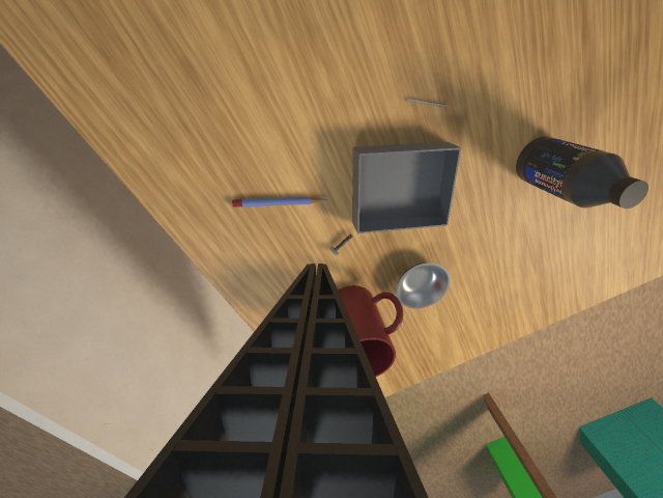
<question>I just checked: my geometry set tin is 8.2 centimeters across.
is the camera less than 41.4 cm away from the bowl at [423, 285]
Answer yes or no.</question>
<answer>No.</answer>
